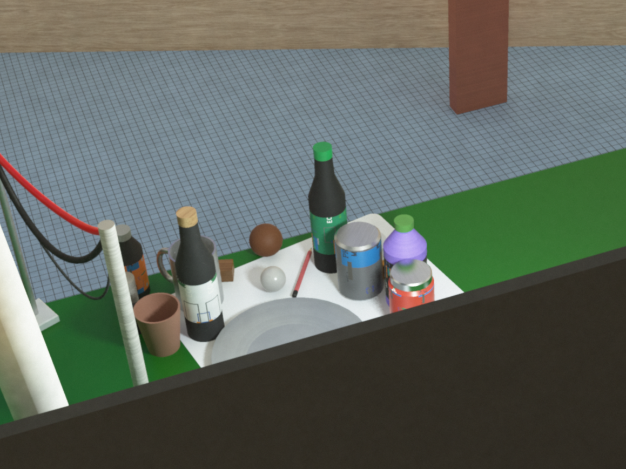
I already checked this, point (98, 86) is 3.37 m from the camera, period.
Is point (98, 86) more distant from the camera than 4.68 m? Nope
